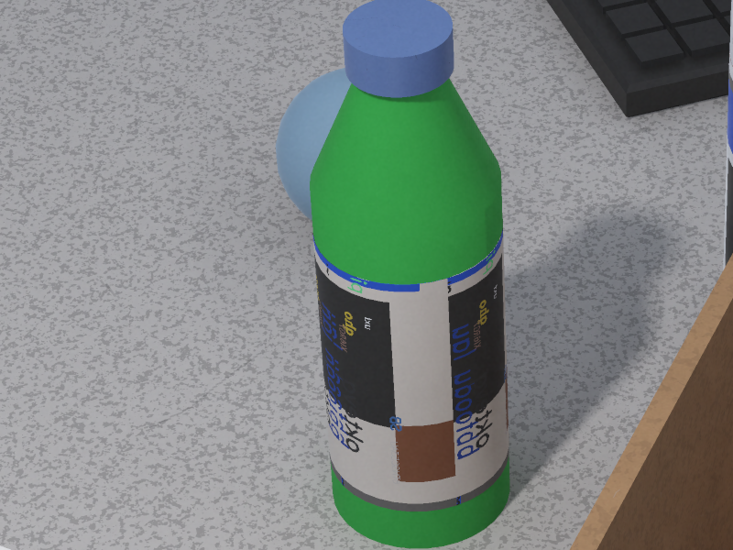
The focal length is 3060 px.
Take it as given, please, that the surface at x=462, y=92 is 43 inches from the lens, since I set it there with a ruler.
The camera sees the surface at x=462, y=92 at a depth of 43 inches.
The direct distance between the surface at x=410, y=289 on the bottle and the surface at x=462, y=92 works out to 10 inches.
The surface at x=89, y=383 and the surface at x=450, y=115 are 8 inches apart.
